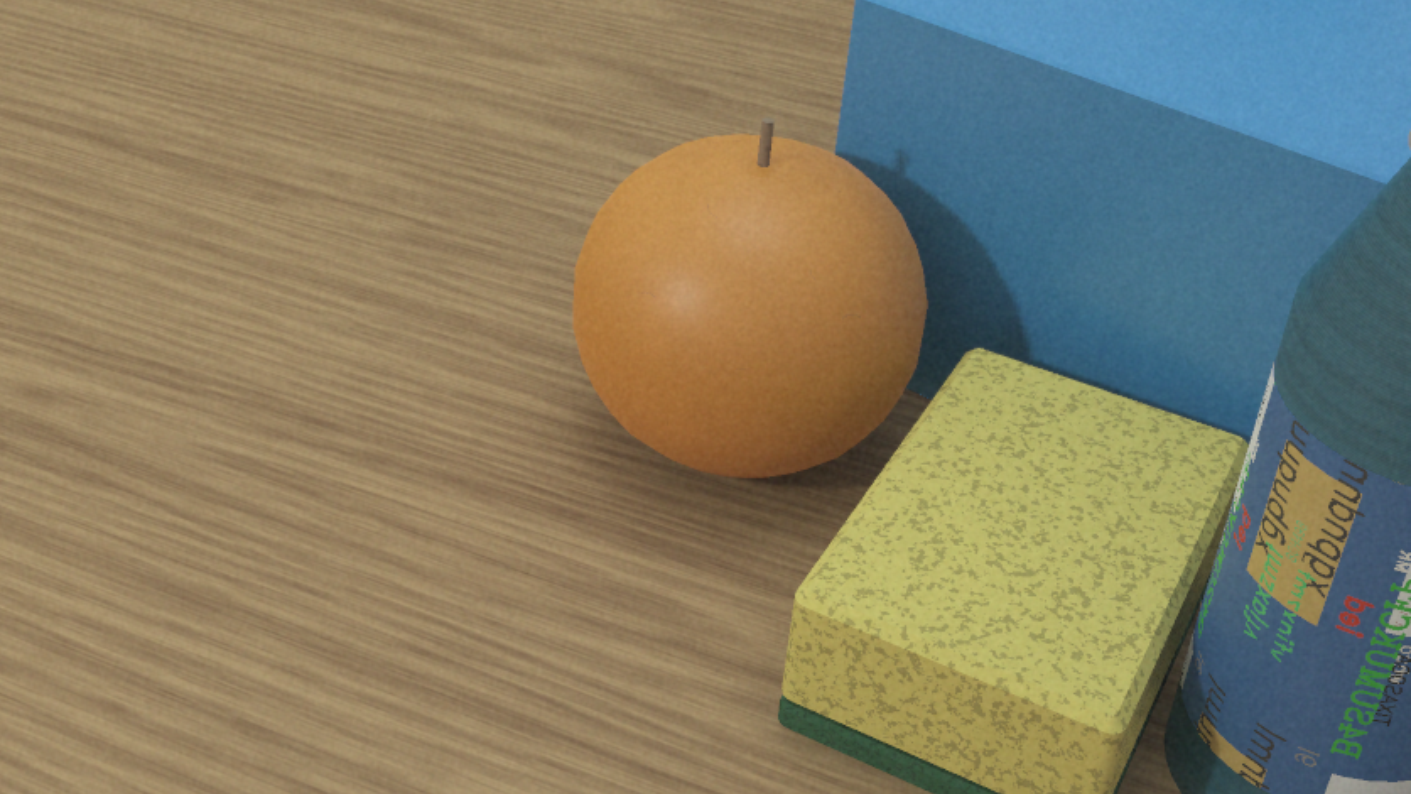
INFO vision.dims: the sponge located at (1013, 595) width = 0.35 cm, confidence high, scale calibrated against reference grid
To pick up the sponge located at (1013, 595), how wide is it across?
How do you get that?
0.35 cm can't be right, so I'll go by the picture.
Depth ≈ 34.0 cm
Edges: (853, 513), (1176, 655)
Span in the image = √((1176 − 853)² + (655 − 513)²) = 353 px
Focal length ≈ 1890 px
Physical span = depth × span in the image / focal length = 34.0 × 353 / 1890 = 6.4 cm
